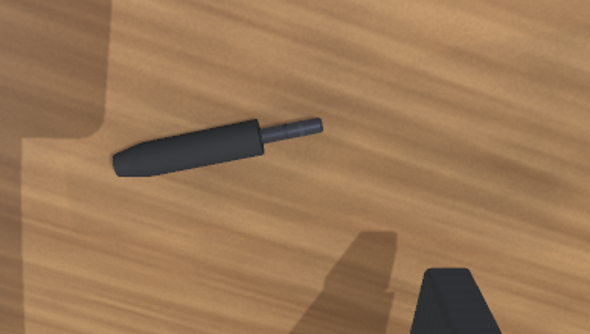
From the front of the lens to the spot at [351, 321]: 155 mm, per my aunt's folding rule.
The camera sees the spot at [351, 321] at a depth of 155 mm.
